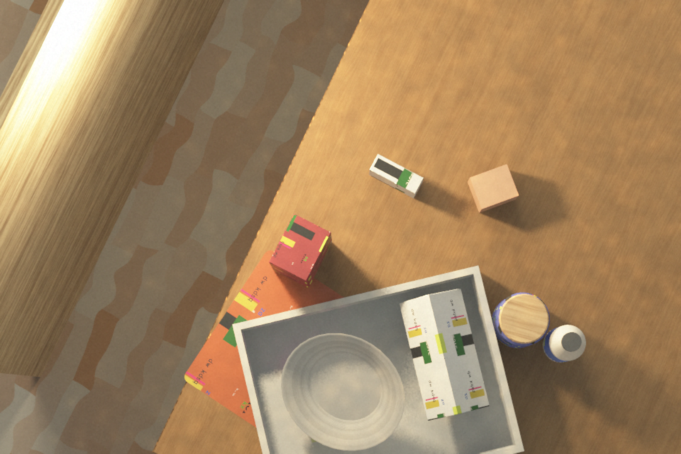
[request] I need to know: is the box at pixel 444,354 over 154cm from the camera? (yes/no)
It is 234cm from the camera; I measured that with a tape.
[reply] Yes
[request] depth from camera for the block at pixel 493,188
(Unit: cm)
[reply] Approx. 239cm
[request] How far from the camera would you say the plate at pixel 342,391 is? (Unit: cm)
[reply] Approx. 236cm
